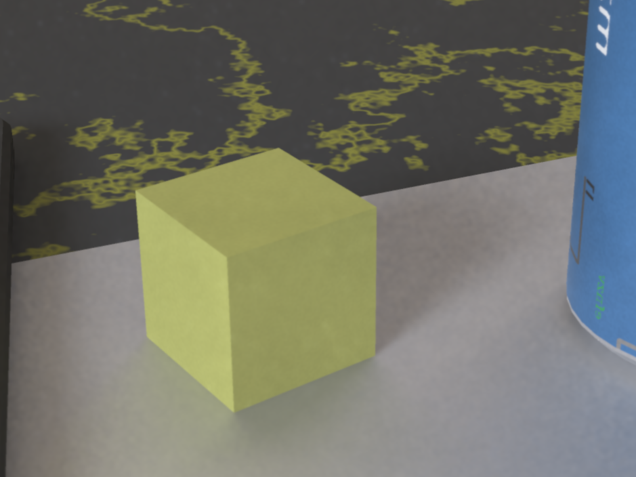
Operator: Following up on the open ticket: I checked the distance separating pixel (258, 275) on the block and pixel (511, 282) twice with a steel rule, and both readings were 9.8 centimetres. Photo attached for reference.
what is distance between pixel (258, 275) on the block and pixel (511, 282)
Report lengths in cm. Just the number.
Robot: 9.8
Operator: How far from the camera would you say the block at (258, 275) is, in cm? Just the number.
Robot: 34.6
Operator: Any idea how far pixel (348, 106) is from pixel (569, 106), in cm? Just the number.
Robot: 8.2
